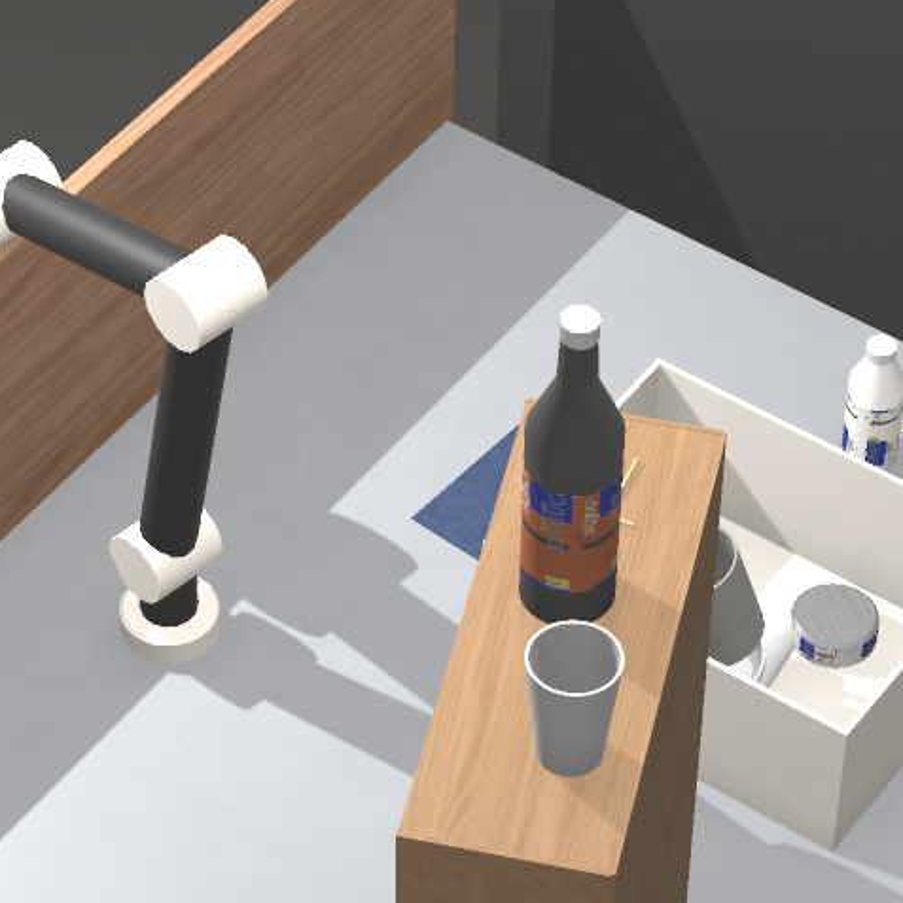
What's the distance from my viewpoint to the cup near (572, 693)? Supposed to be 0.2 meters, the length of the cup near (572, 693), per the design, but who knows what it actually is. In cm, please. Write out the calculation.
True span ≈ 11.9 cm
Edge pixels: (574, 621), (574, 775)
Span in pixels = 775 − 621 = 154 px
Focal length ≈ 4300 px
Distance from the camera = focal length × true span / span in pixels = 4300 × 11.9 / 154 = 332.3 cm
